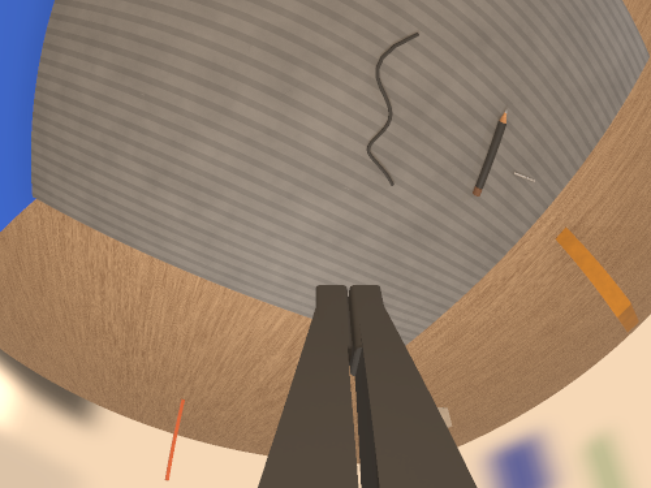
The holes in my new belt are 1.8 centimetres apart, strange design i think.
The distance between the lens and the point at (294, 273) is 46.5 centimetres.
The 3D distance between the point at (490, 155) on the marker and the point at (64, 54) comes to 59 centimetres.
